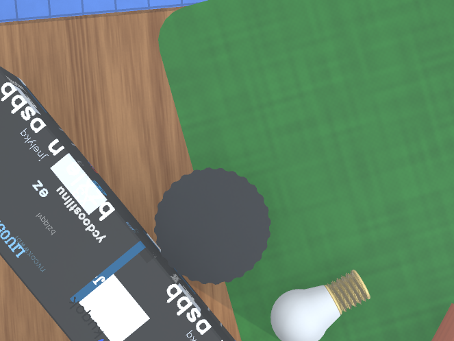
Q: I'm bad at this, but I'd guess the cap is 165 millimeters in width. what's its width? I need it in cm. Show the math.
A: Distance ≈ 29.6 cm
Endpoints: (155, 223), (269, 229)
Apparent size = √((269 − 155)² + (229 − 223)²) = 114 px
Focal length ≈ 750 px
True size = distance × apparent size ÷ focal length = 29.6 × 114 ÷ 750 = 4.5 cm
